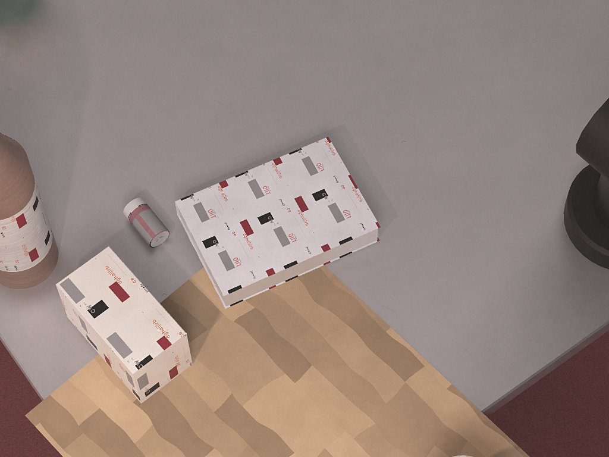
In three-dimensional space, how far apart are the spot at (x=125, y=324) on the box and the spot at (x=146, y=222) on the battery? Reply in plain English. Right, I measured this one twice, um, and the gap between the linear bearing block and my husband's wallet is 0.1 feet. roughly 0.5 feet
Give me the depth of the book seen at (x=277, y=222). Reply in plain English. Roughly 5.2 feet.
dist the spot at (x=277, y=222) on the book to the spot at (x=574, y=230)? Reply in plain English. Approximately 1 foot.
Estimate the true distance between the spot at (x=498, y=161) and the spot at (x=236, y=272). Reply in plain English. About 1 foot.
